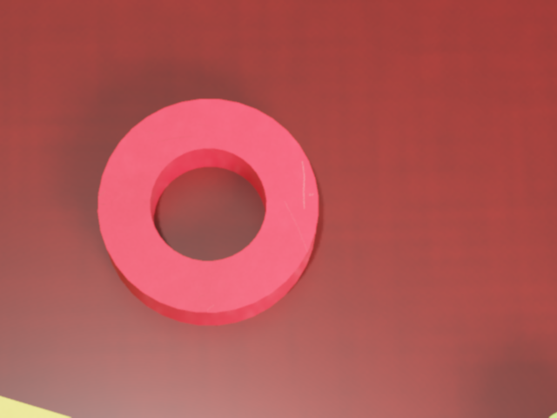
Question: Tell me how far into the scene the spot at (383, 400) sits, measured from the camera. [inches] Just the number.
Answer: 20.9

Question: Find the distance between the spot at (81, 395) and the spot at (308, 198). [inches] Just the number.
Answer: 3.3

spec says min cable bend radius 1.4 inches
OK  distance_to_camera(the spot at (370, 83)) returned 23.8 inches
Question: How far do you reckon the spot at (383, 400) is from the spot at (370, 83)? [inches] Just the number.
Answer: 4

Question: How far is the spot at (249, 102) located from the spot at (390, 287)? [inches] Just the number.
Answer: 2.9

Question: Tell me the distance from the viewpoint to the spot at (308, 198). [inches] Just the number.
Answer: 22.6

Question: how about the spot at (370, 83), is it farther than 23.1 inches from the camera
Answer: yes

